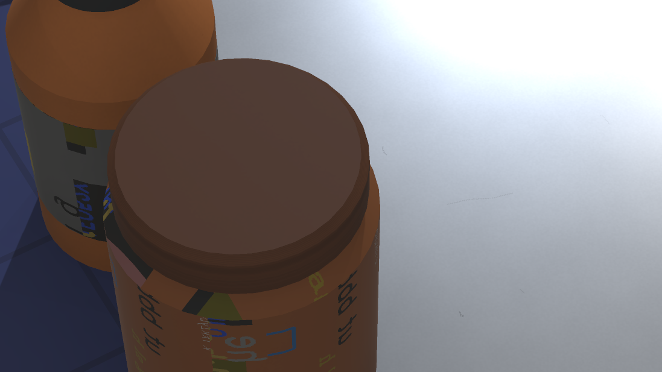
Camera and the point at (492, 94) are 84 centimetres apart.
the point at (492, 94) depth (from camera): 84 centimetres
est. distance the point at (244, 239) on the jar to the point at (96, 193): 13.2 centimetres
